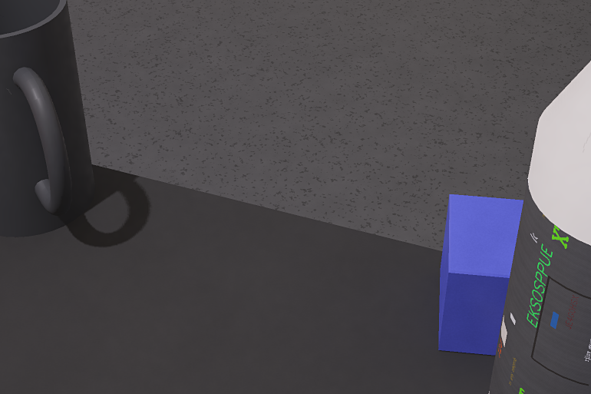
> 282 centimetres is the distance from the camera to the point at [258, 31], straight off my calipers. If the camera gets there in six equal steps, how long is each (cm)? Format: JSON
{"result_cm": 47}
